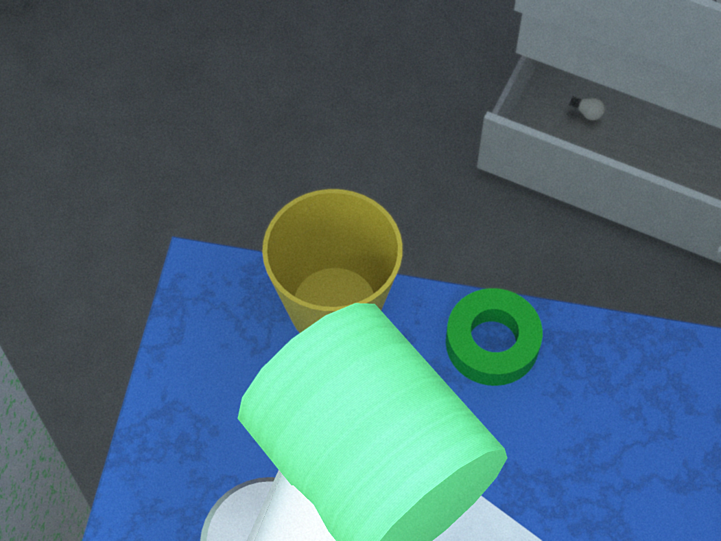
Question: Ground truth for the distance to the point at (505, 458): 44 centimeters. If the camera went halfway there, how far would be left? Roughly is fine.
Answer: 22 centimeters.

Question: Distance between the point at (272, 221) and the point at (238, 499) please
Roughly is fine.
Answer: Approx. 20 centimeters.

